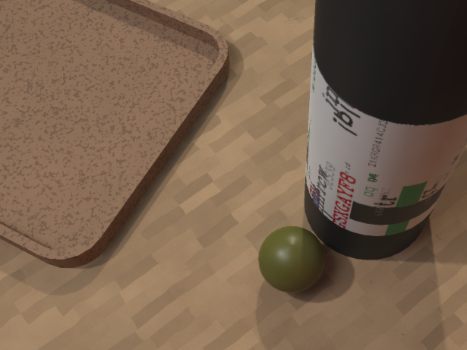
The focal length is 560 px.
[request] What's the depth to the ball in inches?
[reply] 13.4 inches
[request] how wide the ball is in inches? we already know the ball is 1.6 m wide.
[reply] That 1.6 m doesn't fit this picture. I'd estimate 1.6 inches.
